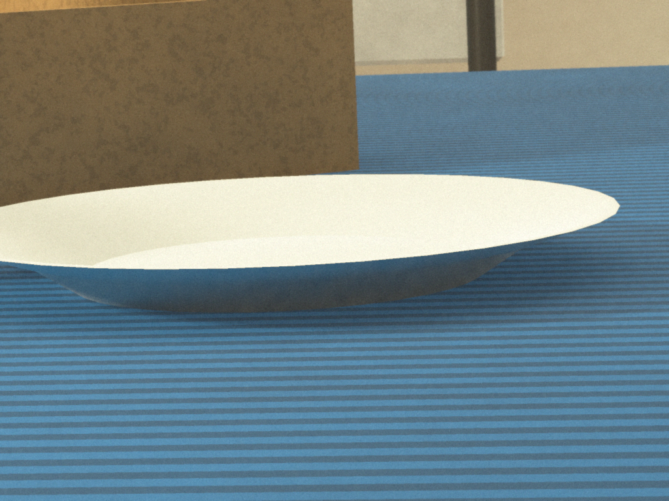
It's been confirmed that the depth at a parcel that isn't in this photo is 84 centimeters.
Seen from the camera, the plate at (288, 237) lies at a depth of 75 centimeters.
